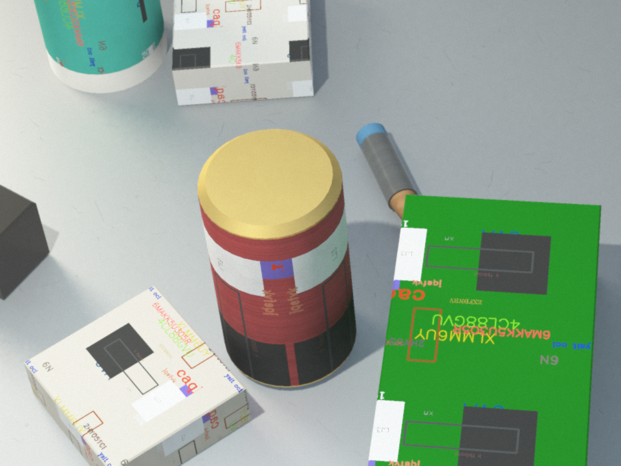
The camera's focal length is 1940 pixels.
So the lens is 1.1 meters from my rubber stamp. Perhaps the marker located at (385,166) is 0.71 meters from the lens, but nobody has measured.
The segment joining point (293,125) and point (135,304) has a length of 0.16 meters.
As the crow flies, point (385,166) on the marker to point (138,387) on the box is 0.19 meters.
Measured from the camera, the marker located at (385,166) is 1.02 meters away.
